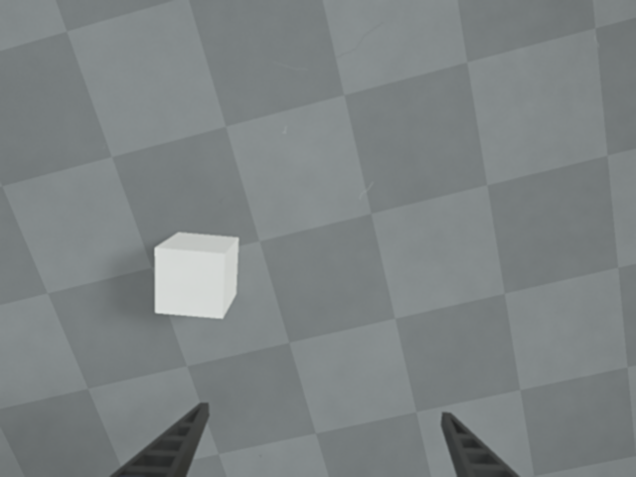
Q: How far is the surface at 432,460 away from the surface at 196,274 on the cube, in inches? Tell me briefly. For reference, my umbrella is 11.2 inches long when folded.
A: I'd say 5.6 inches.
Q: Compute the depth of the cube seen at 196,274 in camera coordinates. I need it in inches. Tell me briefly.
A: 6 inches or so.
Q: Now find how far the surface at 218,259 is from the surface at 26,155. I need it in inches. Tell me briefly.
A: The distance is about 3.6 inches.
